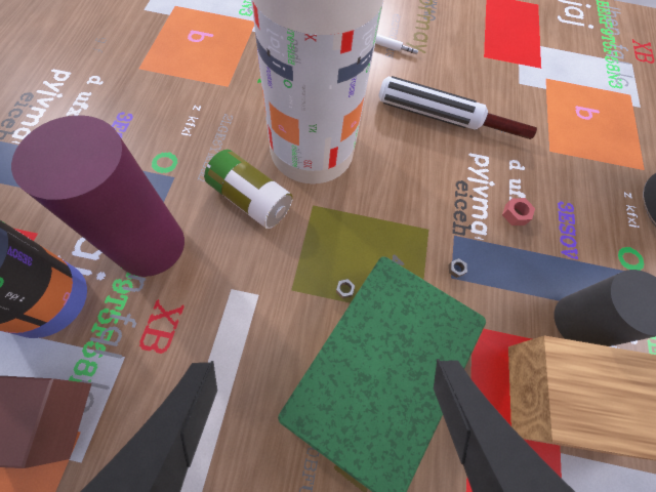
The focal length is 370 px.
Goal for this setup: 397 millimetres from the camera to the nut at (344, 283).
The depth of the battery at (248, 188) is 219 millimetres.
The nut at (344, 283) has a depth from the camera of 222 millimetres.
